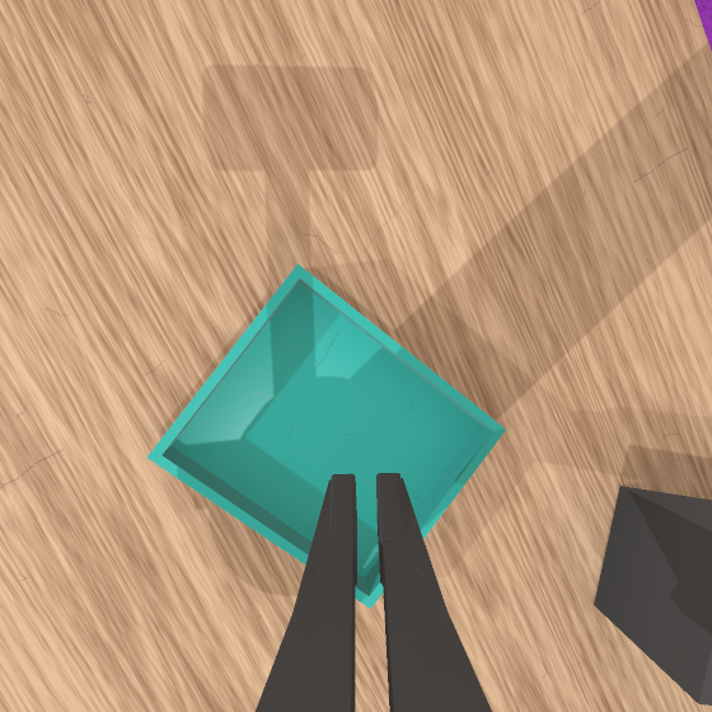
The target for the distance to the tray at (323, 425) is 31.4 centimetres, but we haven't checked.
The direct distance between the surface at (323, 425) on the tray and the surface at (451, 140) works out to 11.4 centimetres.
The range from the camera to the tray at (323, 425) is 16.4 centimetres.
